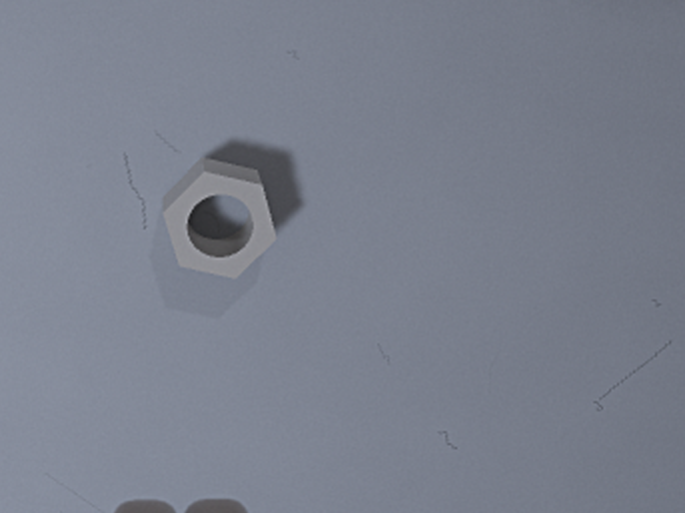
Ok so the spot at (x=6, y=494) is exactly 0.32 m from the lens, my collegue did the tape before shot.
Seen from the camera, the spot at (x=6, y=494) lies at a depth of 0.32 m.
